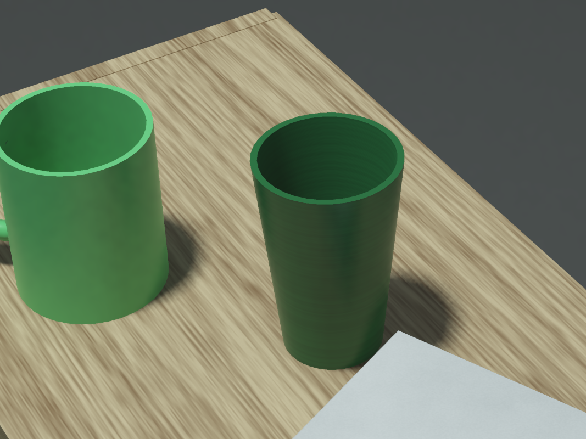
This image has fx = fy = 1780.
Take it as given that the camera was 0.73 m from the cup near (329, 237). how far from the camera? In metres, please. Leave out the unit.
0.73

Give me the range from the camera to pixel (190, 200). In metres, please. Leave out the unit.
0.888

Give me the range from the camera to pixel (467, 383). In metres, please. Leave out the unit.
0.693

